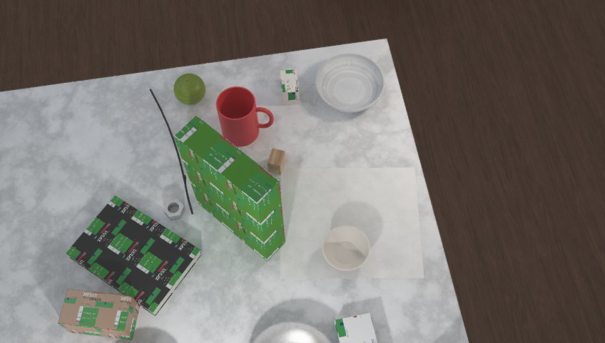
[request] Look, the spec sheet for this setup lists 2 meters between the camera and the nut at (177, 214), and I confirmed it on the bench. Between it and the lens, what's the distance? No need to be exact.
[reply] 2 meters
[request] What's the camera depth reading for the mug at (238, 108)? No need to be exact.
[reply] 2.1 meters
